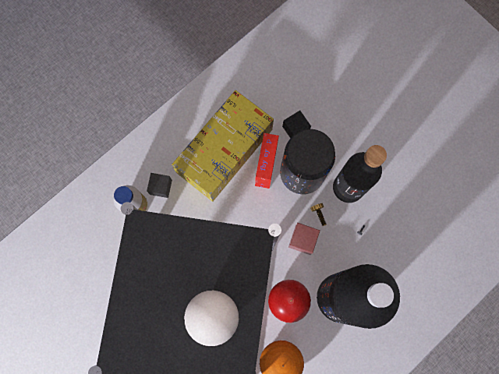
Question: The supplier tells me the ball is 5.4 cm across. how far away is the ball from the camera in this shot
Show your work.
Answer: Physical span = 5.4 cm, as given
Edges: (185, 318), (238, 318)
Span in the image = 238 − 185 = 53 px
Focal length ≈ 550 px
Distance = focal length × physical span ÷ span in the image = 550 × 5.4 ÷ 53 = 56.0 cm
